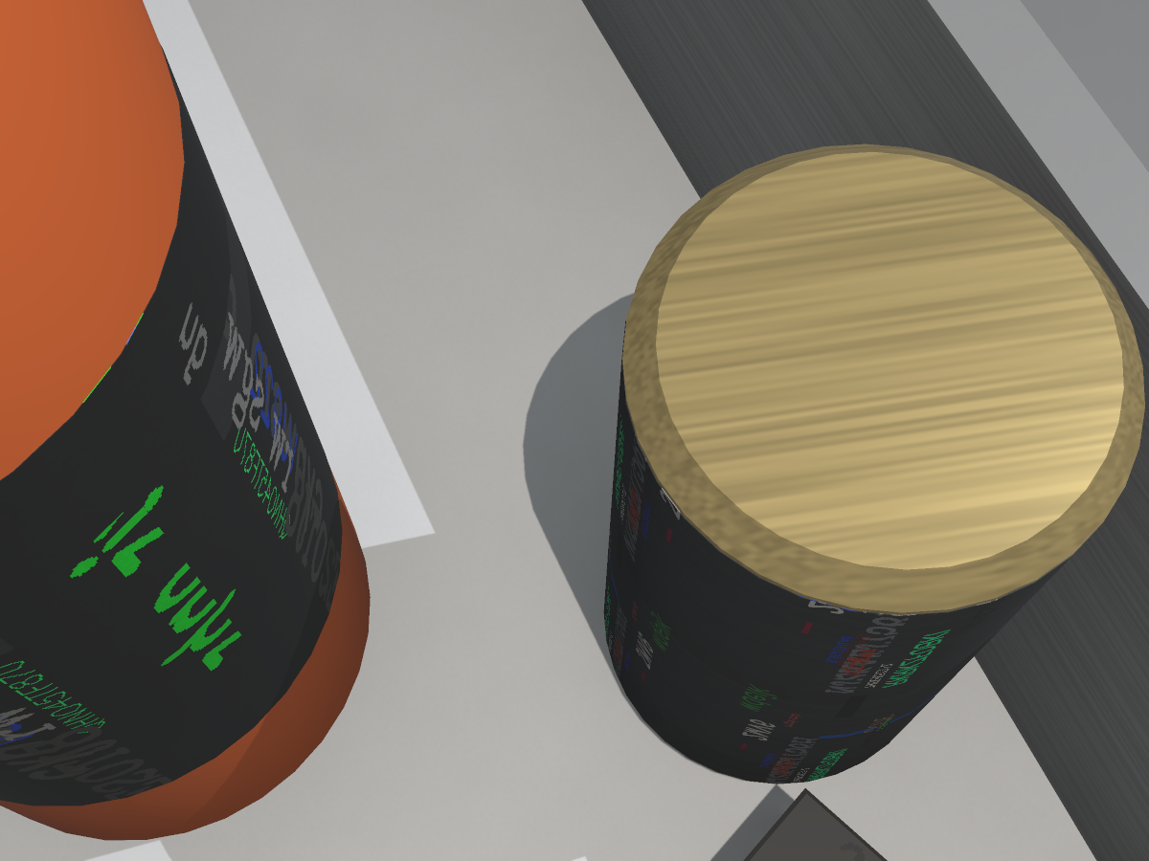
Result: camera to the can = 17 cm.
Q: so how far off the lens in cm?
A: 17
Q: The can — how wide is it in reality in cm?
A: 6.3
